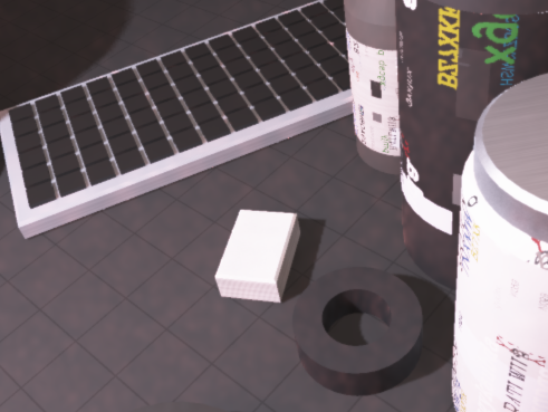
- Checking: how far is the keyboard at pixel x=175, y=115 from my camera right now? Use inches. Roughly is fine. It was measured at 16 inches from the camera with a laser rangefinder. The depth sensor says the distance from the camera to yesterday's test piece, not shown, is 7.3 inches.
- 16 inches
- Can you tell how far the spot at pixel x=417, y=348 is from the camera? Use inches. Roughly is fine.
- 11 inches
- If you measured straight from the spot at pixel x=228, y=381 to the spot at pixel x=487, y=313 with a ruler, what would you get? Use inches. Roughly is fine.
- 5 inches
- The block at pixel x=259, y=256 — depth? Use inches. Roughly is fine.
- 12 inches
